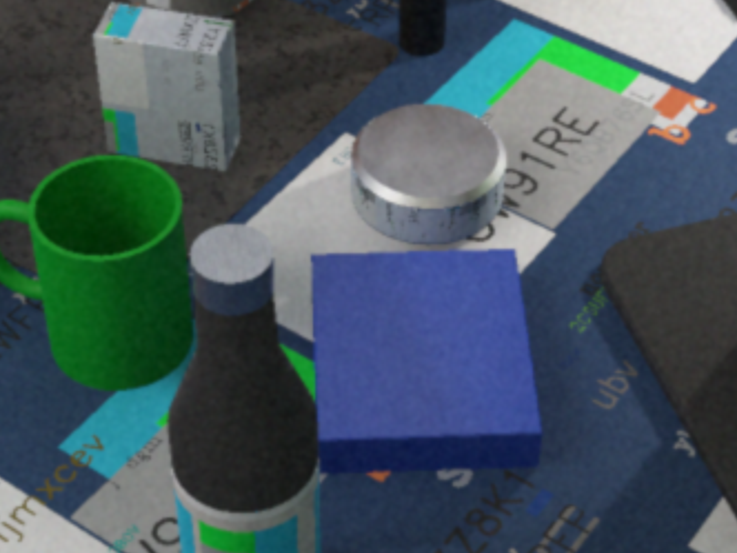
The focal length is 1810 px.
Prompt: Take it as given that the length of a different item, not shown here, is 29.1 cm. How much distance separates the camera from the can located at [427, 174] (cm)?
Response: 97.2 cm

